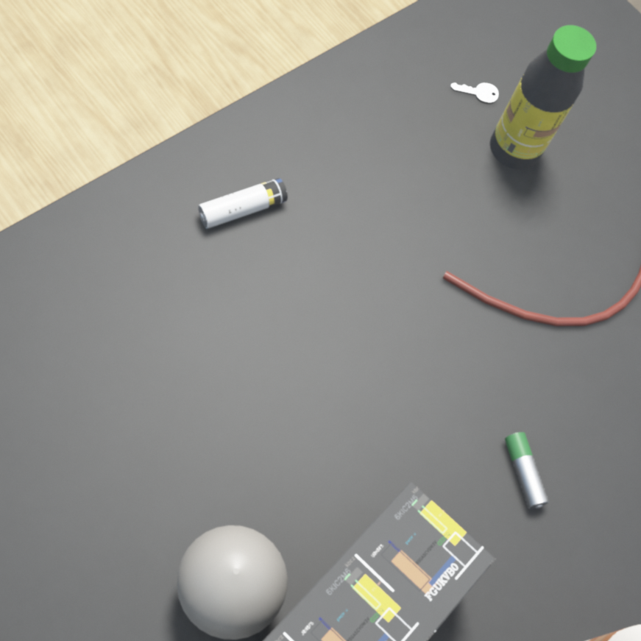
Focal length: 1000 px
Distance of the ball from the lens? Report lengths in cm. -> 56.8
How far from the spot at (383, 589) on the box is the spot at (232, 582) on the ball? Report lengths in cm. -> 8.6
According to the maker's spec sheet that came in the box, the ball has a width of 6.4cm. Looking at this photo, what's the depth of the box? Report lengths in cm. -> 56.3
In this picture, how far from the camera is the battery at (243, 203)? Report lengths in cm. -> 72.3
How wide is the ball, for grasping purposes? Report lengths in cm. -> 6.4
